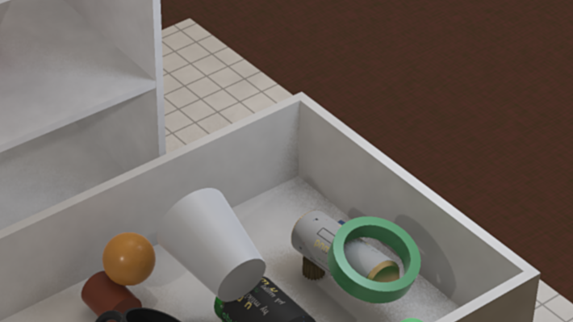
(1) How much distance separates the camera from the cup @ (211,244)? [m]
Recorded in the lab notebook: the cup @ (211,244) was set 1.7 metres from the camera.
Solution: 1.7 metres
